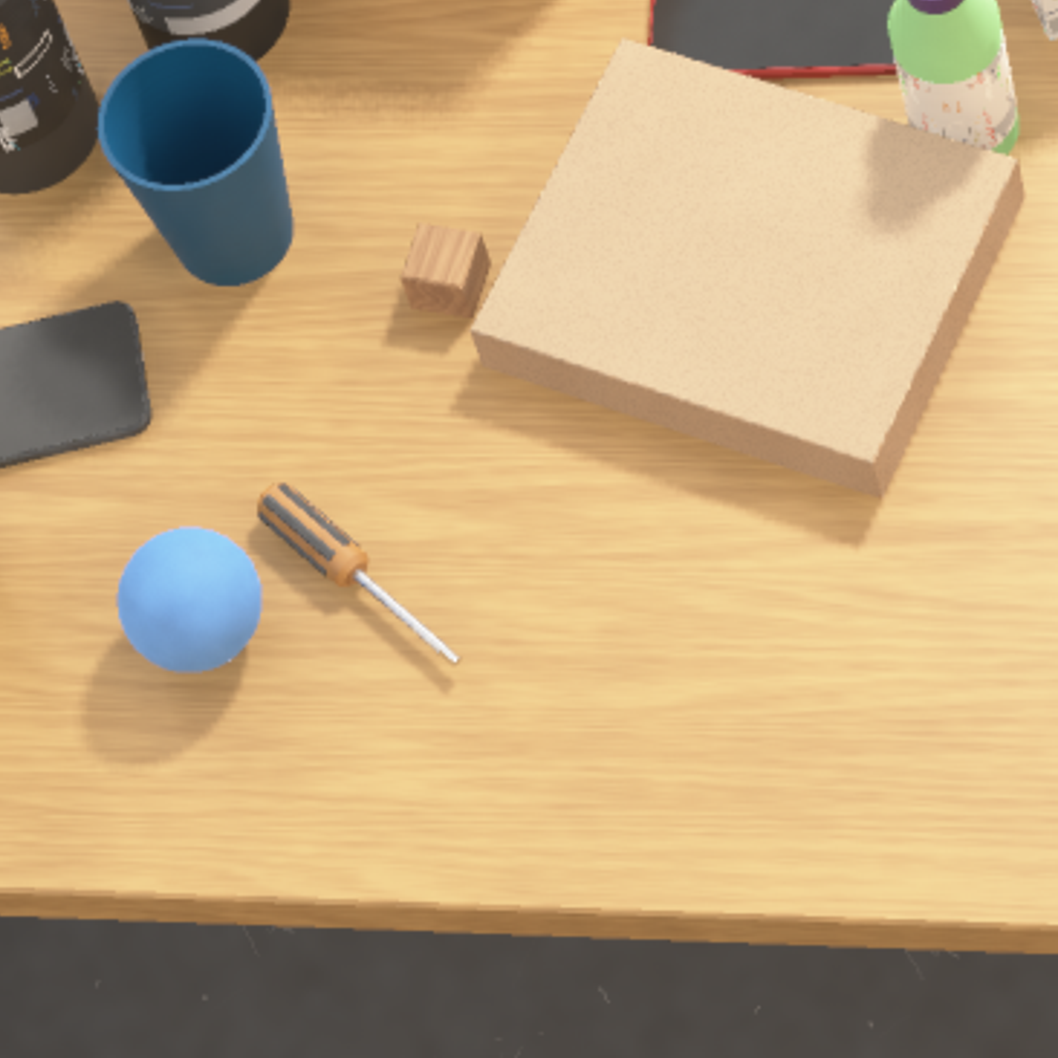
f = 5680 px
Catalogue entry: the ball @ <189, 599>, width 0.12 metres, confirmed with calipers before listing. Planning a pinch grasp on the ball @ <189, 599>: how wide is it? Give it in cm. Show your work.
Physical size = 12.0 cm, as given
No estimate is needed, so the answer is 12.0 cm.
